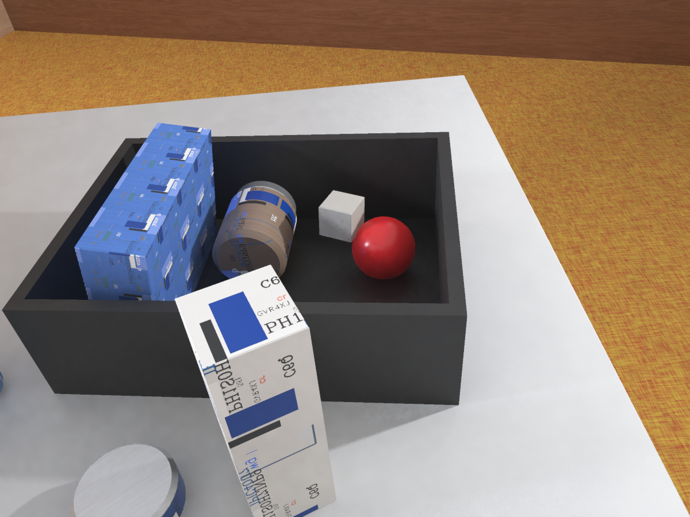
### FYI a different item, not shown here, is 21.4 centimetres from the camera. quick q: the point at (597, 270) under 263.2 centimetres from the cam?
yes

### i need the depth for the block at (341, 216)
64.3 centimetres

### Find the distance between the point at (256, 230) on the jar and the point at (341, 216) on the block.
9.3 centimetres

